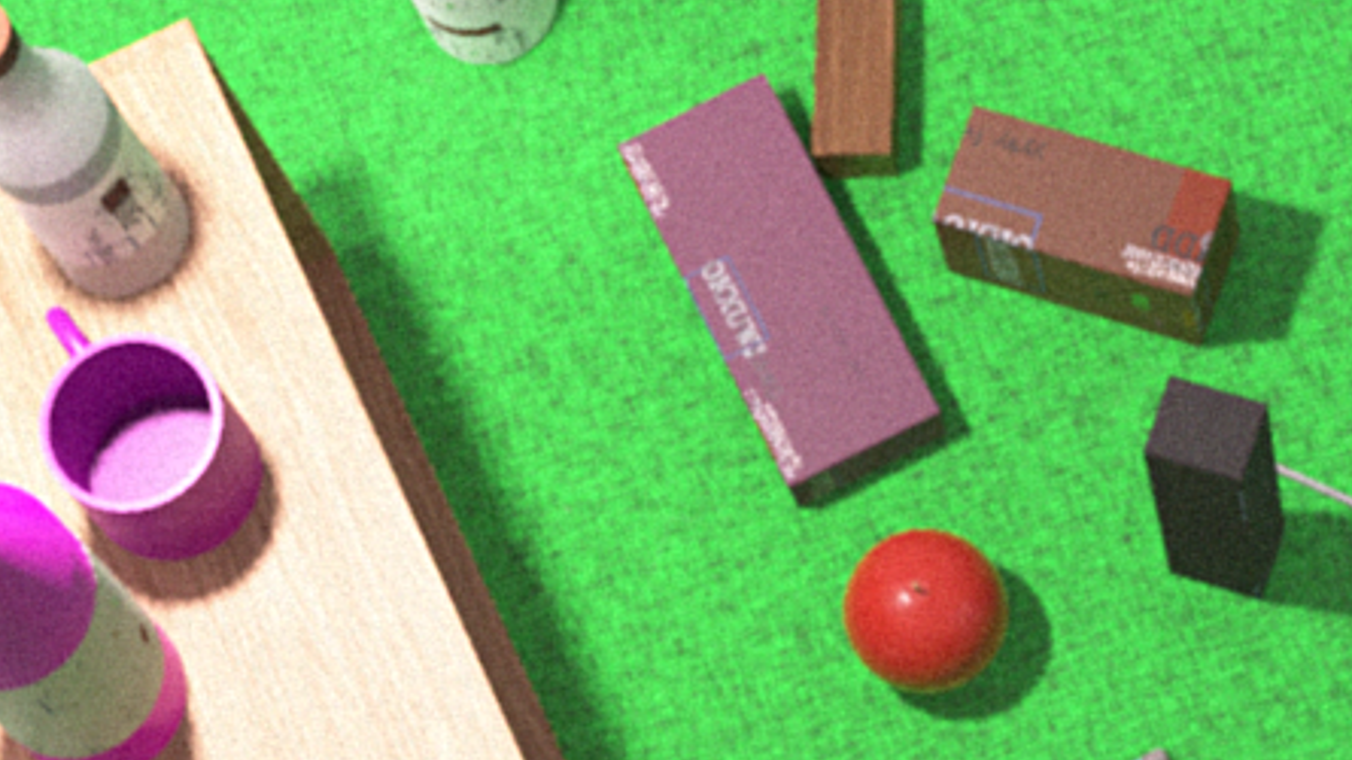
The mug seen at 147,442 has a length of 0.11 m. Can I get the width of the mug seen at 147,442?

0.08 m

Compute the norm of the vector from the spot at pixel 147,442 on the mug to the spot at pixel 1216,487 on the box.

0.48 m

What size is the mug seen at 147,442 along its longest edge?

0.11 m

